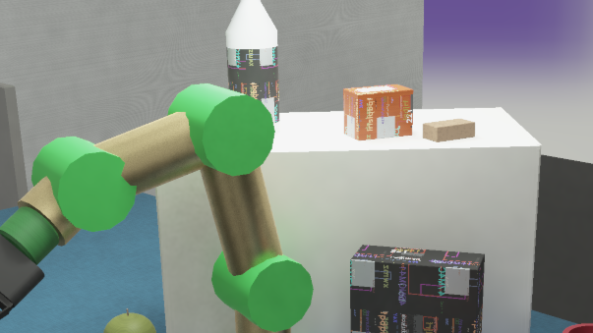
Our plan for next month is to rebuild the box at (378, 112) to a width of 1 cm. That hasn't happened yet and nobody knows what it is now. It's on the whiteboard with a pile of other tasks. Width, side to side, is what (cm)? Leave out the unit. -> 9
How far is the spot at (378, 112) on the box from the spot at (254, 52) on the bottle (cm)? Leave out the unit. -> 18
